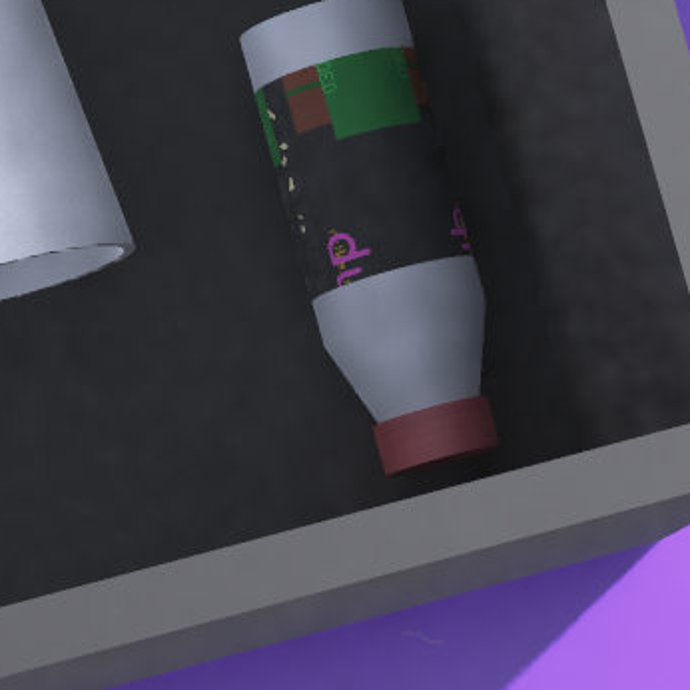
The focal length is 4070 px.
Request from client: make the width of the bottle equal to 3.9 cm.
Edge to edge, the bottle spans 4.2 cm.
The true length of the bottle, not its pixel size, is 12.1 cm.
